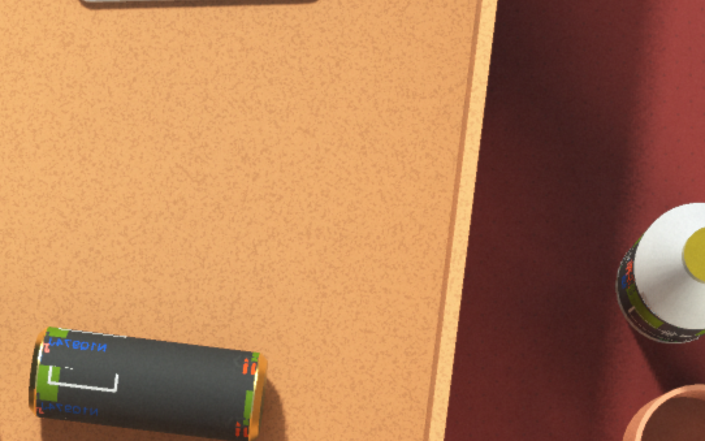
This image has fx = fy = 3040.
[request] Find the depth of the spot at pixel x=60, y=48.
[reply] 1.82 meters.
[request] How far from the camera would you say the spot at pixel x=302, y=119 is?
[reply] 1.81 meters.
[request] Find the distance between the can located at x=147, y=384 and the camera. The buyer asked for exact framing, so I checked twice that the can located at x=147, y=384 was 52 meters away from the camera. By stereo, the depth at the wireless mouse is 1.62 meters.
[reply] 52 meters can't be right. It looks like about 1.74 meters.
